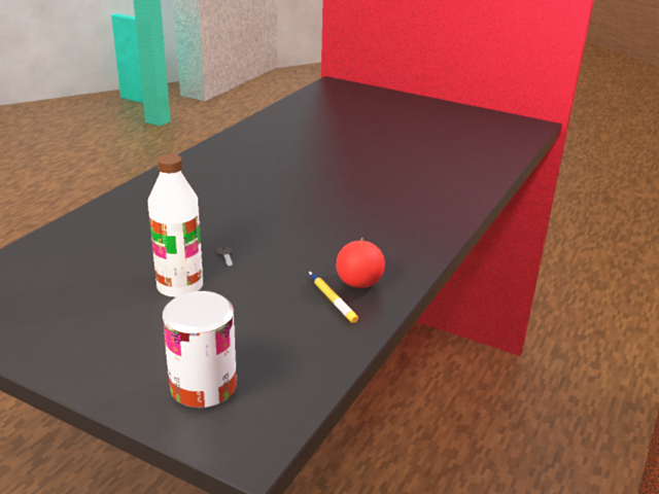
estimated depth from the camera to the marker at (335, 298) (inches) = 39.2
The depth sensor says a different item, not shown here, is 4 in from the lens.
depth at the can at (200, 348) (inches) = 30.6
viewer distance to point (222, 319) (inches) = 30.8
